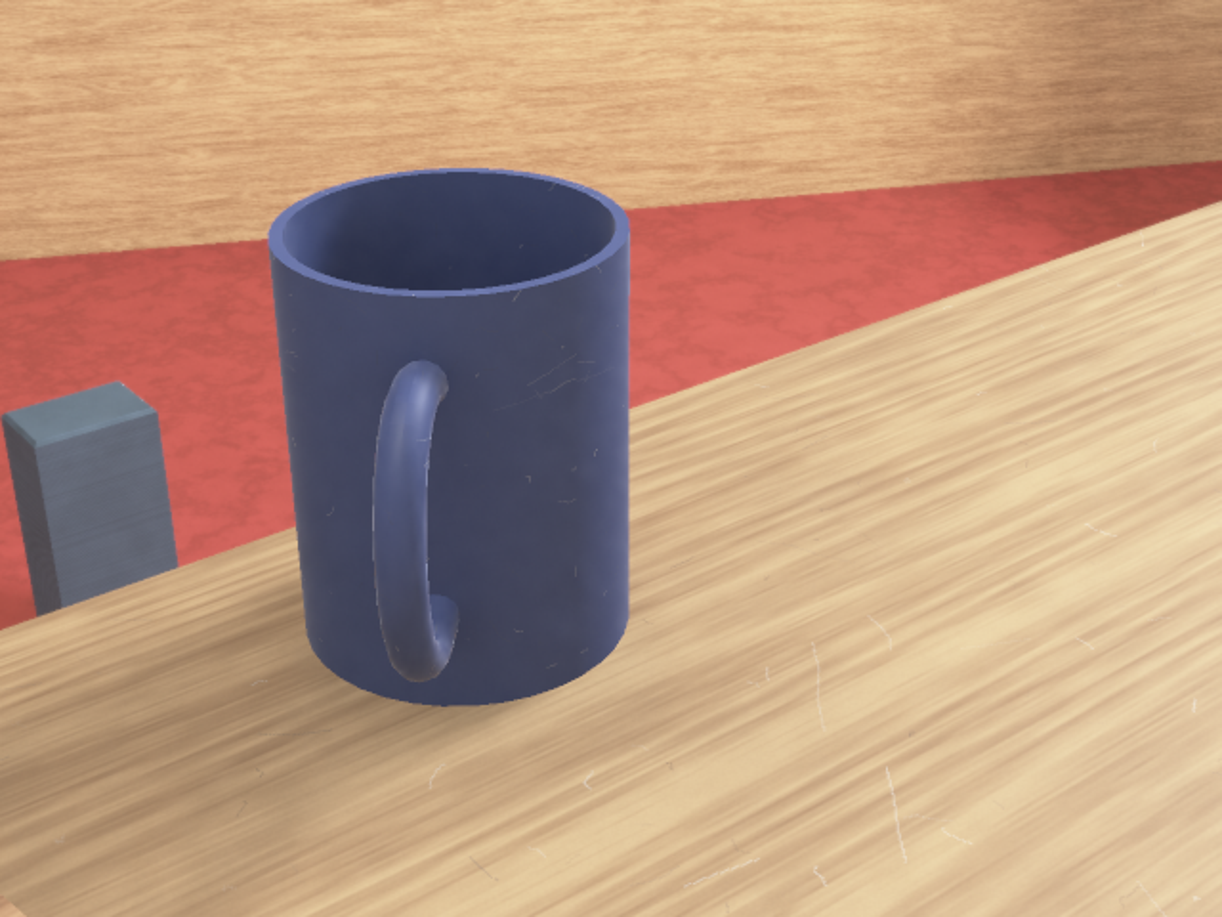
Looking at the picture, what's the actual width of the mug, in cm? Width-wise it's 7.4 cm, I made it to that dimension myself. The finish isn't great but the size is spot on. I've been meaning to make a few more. 7.4 cm
